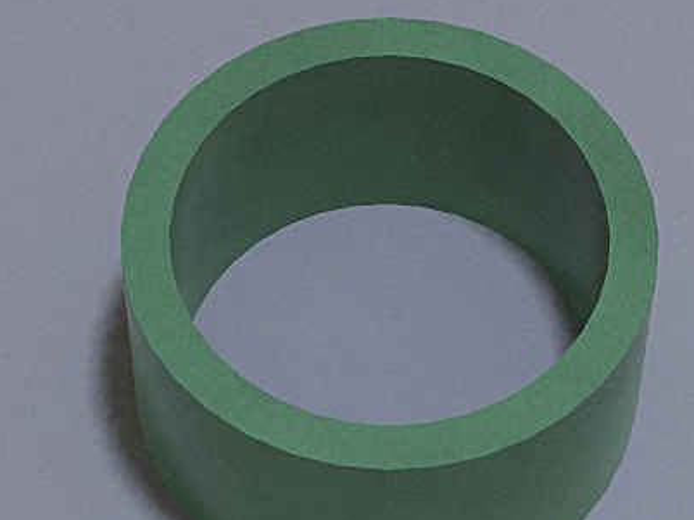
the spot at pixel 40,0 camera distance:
654 mm
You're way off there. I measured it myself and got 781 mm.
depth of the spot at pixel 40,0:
781 mm
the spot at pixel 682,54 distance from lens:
773 mm
